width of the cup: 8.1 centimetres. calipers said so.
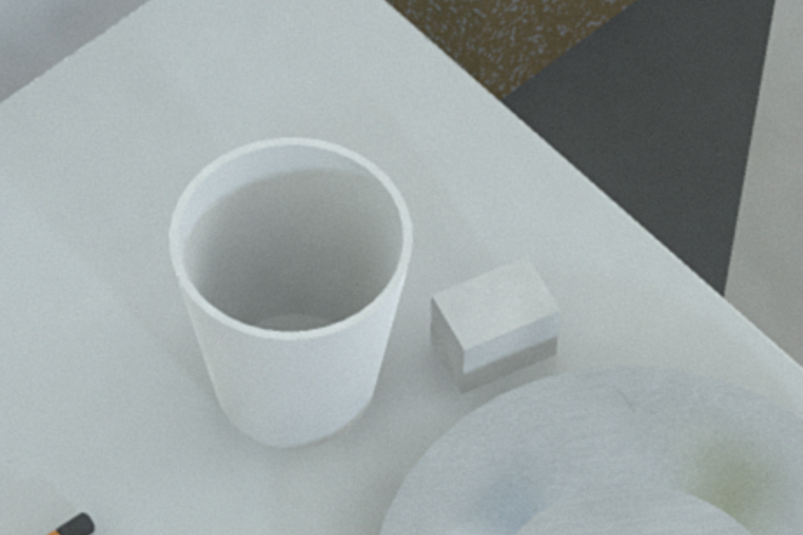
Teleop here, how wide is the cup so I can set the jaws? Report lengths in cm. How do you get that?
Actual size = 8.1 cm (given)
No estimate is needed, so the answer is 8.1 cm.
